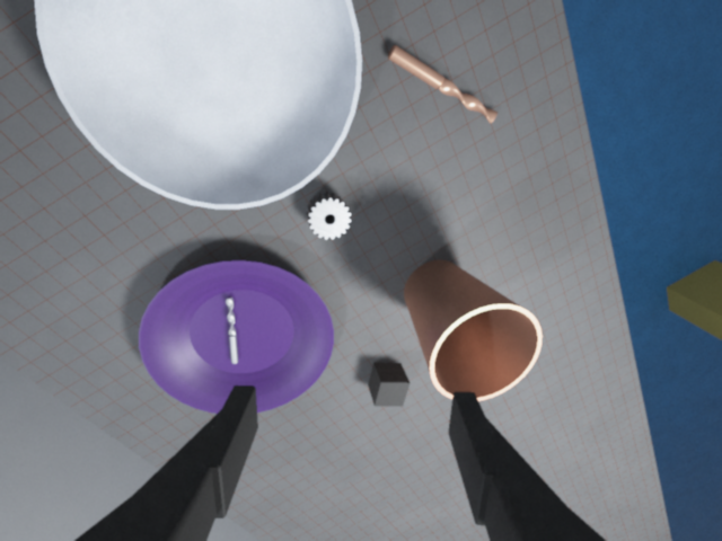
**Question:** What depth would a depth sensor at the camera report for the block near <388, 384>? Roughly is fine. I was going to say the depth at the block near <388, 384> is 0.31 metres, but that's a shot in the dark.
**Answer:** 0.36 metres

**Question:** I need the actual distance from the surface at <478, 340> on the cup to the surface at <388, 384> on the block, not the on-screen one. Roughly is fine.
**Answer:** 0.1 metres

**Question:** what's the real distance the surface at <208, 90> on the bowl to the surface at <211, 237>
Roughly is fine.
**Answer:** 0.1 metres

